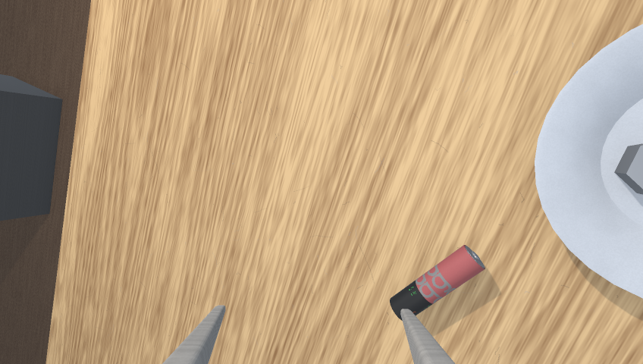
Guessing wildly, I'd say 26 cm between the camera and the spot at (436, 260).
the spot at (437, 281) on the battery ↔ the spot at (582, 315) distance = 8 cm.
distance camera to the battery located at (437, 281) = 20 cm.
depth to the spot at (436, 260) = 21 cm.
